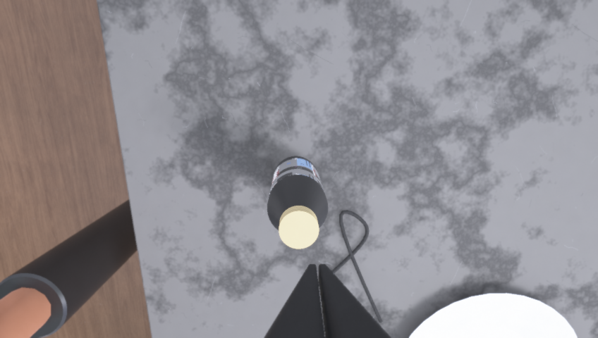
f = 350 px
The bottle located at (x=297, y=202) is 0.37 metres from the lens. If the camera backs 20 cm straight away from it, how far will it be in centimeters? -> 57
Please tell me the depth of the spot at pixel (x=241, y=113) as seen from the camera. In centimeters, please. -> 54.1
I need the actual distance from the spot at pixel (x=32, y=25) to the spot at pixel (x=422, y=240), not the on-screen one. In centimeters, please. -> 187.9
